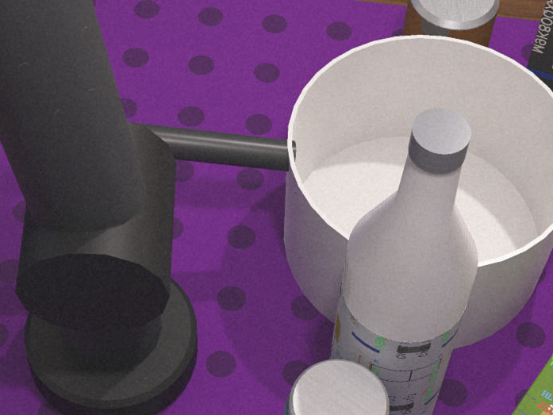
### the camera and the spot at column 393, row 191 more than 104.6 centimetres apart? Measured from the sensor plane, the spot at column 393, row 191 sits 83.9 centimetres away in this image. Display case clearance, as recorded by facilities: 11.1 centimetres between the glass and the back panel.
No.

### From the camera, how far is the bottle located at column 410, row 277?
60.7 centimetres.

